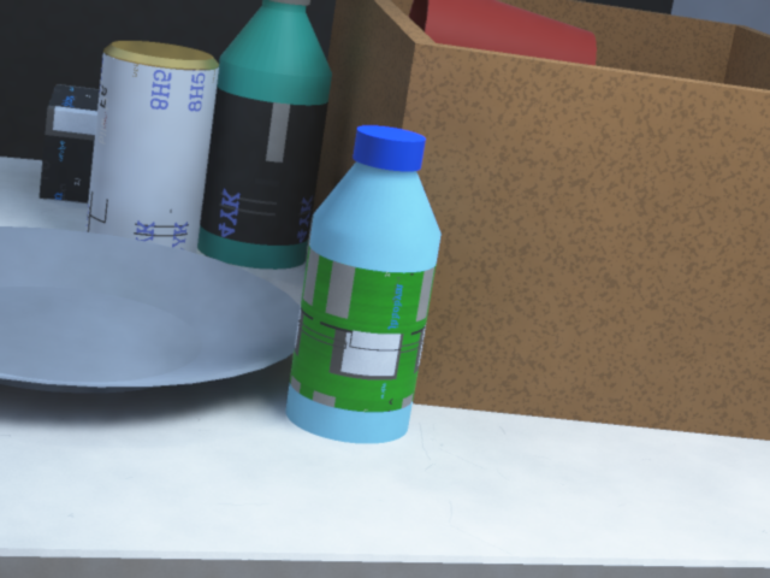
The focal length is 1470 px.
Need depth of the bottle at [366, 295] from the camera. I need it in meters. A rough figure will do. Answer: 0.63 metres.
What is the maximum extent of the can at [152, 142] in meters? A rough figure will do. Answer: 0.11 metres.
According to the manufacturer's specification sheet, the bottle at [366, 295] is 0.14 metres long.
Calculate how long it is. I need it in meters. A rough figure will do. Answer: 0.14 metres.
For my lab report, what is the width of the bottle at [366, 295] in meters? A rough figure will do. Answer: 0.06 metres.
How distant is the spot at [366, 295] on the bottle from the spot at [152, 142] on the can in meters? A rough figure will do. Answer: 0.25 metres.
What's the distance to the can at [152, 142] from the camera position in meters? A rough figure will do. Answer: 0.84 metres.
